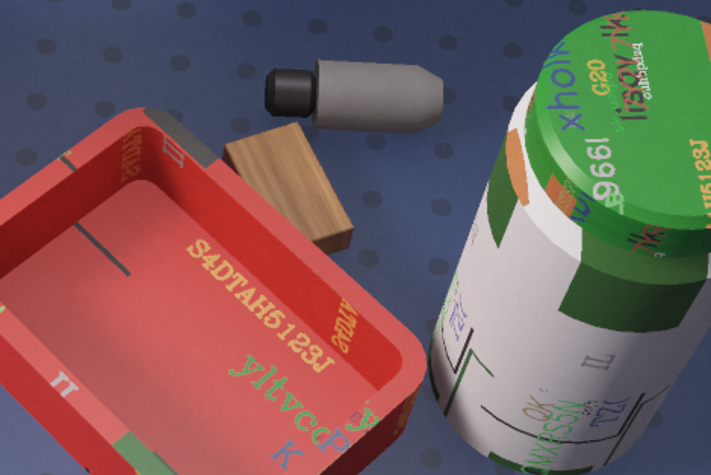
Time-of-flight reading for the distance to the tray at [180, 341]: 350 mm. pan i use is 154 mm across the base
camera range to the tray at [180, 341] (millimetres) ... 350
